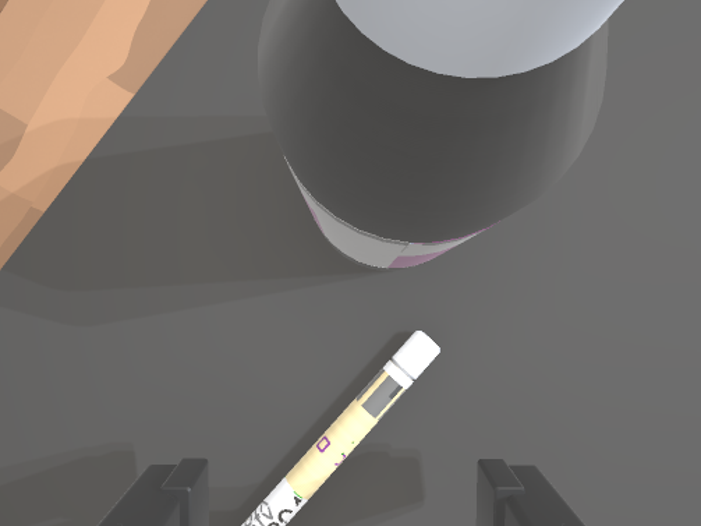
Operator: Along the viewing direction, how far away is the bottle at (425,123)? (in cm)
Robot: ~5.7 cm
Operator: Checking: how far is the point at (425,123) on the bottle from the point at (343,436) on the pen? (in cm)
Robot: ~12 cm
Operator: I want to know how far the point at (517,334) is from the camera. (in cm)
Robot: ~16.8 cm
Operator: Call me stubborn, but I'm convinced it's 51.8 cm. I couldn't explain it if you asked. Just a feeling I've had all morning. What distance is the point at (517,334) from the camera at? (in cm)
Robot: ~16.8 cm
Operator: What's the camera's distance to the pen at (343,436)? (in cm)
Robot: ~15.7 cm
